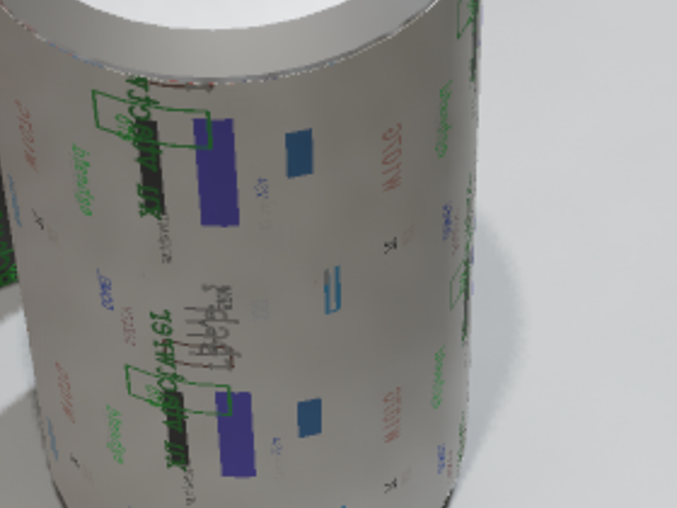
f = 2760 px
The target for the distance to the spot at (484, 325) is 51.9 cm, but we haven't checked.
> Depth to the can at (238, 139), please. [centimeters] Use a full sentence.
In camera coordinates, the can at (238, 139) has a depth of 33.3 cm.
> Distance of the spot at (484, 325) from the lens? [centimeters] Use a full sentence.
The spot at (484, 325) is at a depth of 45 cm.
